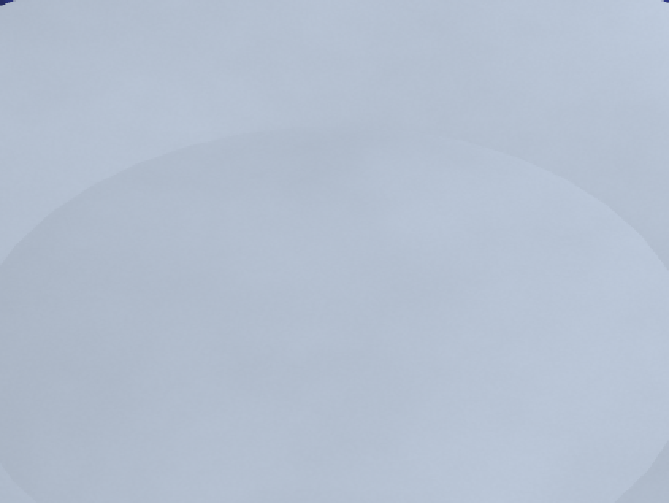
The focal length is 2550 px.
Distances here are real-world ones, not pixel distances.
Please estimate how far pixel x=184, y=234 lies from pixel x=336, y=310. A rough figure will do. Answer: From pixel x=184, y=234 to pixel x=336, y=310 it is 0.04m.
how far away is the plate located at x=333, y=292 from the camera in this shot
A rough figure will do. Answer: The camera sees the plate located at x=333, y=292 at a depth of 0.56m.
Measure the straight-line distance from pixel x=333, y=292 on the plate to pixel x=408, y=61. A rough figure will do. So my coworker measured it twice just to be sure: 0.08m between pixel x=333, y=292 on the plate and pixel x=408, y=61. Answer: Between pixel x=333, y=292 on the plate and pixel x=408, y=61, the distance is 0.08m.
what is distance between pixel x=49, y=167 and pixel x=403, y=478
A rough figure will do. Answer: The segment joining pixel x=49, y=167 and pixel x=403, y=478 has a length of 0.12m.
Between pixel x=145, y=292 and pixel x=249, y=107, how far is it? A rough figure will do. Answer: Taking depth into account, pixel x=249, y=107 and pixel x=145, y=292 are 0.07m apart.
